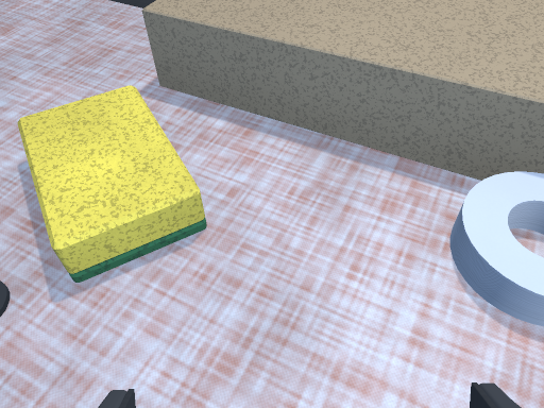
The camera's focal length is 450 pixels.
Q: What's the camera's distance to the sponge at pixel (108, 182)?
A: about 19.5 cm
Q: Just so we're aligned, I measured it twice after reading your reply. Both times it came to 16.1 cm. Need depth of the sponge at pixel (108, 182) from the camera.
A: 16.1 cm
